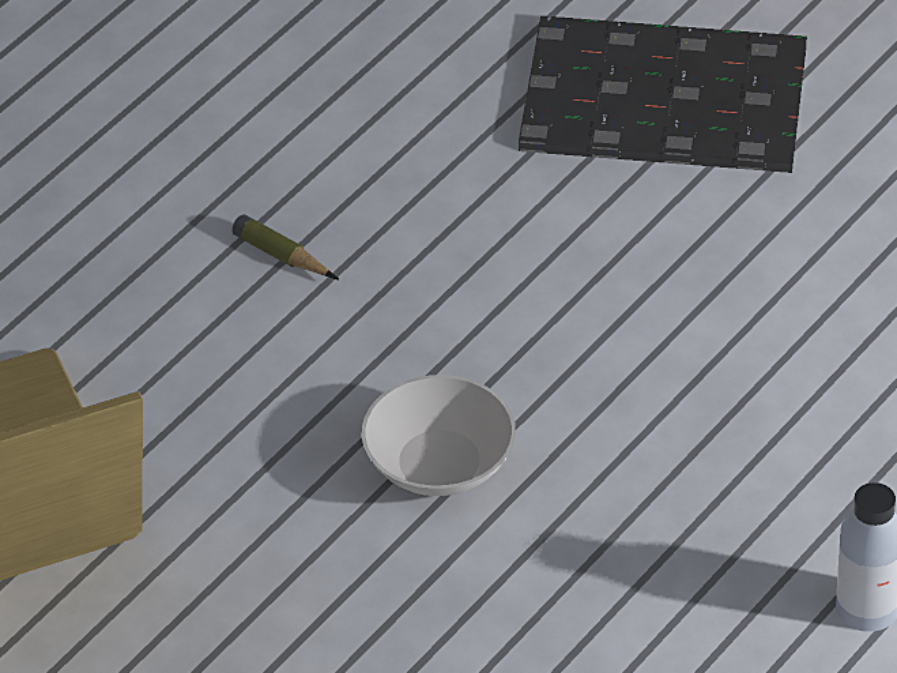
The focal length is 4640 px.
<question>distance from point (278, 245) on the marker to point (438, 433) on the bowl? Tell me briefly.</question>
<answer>Roughly 0.23 m in a straight line.</answer>
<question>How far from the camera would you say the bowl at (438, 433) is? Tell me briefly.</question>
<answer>Around 3.55 m.</answer>
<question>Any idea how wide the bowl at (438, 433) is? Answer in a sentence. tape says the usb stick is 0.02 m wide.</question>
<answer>It's about 0.12 m across.</answer>
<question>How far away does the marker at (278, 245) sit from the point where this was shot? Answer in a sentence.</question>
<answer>It's about 3.68 m away.</answer>
